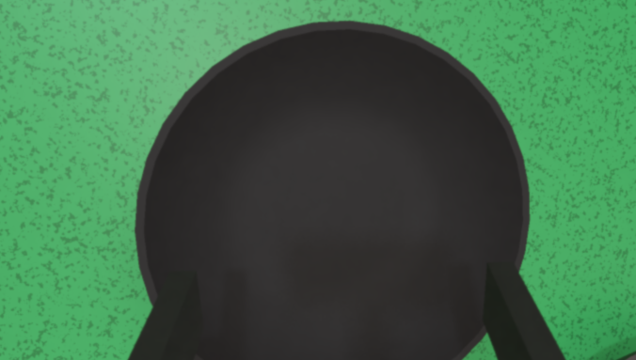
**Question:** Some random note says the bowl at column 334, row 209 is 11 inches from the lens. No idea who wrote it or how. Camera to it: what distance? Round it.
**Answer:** ~10 inches

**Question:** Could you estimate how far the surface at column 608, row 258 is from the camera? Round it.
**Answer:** ~11 inches

